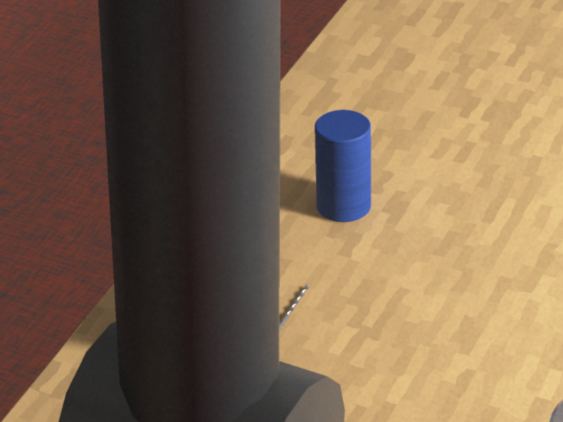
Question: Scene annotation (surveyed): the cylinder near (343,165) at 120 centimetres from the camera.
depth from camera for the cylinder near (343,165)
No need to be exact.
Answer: 120 centimetres

